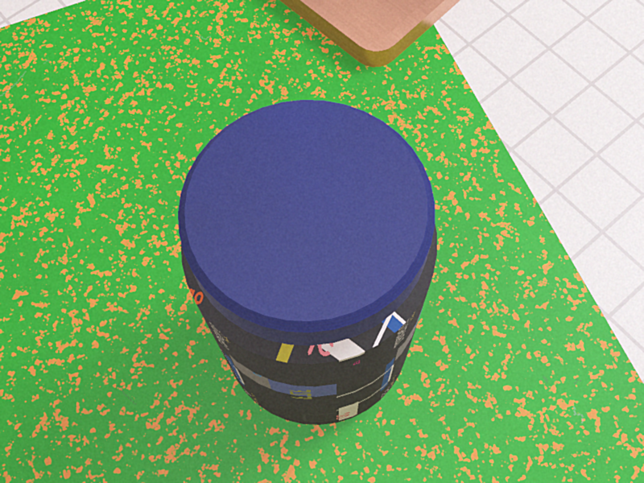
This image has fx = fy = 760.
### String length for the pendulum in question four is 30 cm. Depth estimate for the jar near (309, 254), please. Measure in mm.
176 mm.

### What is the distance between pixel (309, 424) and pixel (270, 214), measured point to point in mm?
116 mm.

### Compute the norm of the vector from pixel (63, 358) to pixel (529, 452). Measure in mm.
171 mm.

